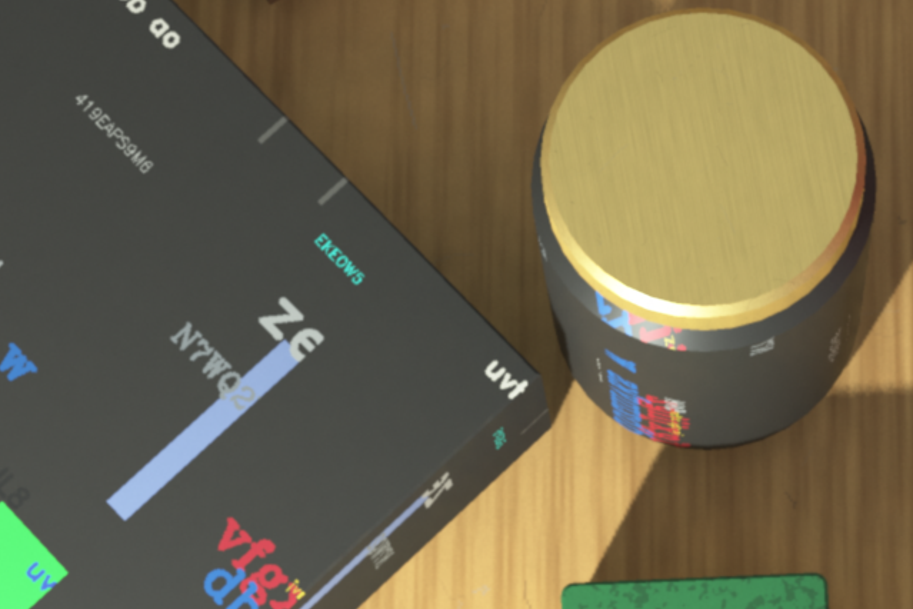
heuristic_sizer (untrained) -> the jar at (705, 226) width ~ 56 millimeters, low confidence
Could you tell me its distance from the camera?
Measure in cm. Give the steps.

Real span ~ 7.7 cm
Edge pixels: (534, 216), (869, 240)
Span in the image = sqrt((869 - 534)**2 + (240 - 216)**2) = 336 px
Focal length ~ 3500 px
Distance from the camera = focal length * real span / span in the image = 3500 * 7.7 / 336 = 80.2 cm
